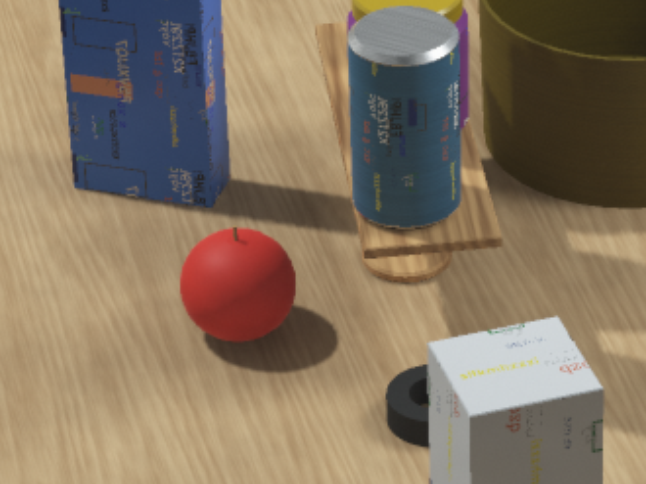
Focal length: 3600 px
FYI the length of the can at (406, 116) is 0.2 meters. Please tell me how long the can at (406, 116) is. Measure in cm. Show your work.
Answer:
Real size = 20.0 cm (given)
No estimate is needed, so the answer is 20.0 cm.
